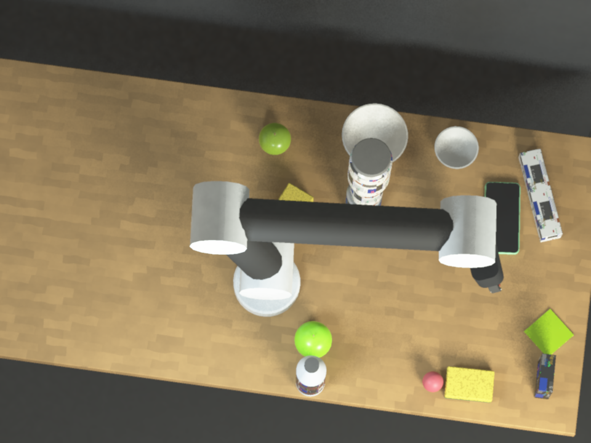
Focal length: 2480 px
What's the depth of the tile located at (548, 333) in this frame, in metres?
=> 5.15 m
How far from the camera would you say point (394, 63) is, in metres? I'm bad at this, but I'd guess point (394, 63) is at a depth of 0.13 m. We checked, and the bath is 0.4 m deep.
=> 5.53 m
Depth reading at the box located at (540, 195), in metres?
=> 5.19 m
